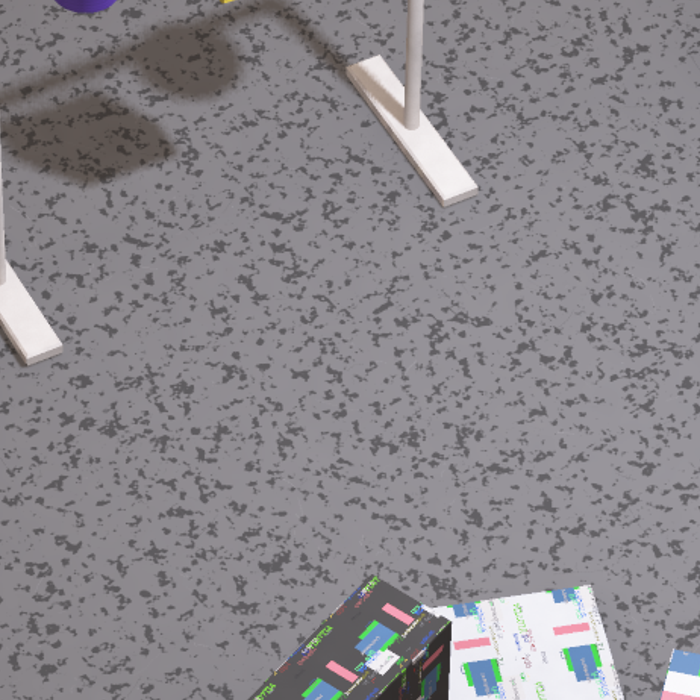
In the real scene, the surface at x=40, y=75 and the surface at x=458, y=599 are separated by 0.61 meters, point to point.
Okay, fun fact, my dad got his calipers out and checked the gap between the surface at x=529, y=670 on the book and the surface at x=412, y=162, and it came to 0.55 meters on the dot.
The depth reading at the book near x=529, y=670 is 4.4 meters.
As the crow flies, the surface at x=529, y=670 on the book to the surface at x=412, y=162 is 0.55 meters.
